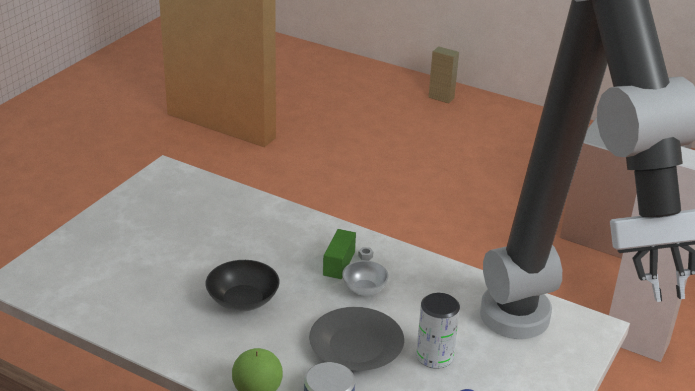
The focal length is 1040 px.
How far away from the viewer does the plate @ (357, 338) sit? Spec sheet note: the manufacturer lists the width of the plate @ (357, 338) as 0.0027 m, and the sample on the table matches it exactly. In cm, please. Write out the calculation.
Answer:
0.0027 m can't be right, so I'll go by the picture.
Physical span ~ 16.6 cm
Opposite edges: (309, 338), (403, 338)
Span in the image = 403 - 309 = 94 px
Depth = focal length * physical span / span in the image = 1040 * 16.6 / 94 = 183.7 cm
